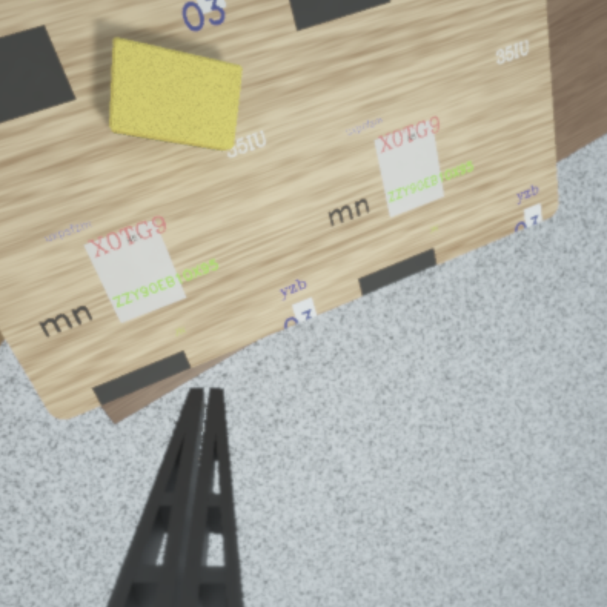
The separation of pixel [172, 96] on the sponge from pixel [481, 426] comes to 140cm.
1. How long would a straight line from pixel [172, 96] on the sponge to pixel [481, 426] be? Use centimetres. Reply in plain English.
Measured point to point, pixel [172, 96] on the sponge and pixel [481, 426] are 140 cm apart.
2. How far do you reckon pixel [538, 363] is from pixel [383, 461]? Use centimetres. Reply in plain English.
The distance from pixel [538, 363] to pixel [383, 461] is 55.4 cm.
